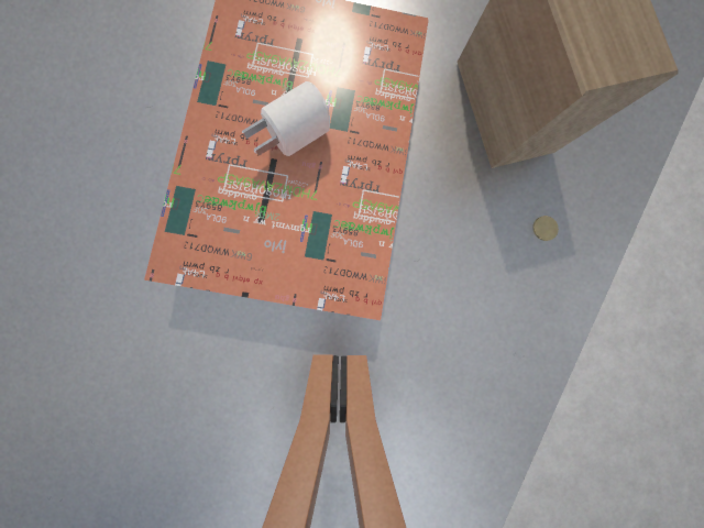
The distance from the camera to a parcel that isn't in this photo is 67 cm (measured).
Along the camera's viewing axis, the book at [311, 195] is 18.4 cm out.
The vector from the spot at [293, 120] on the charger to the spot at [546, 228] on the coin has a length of 20.6 cm.
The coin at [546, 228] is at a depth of 22.3 cm.
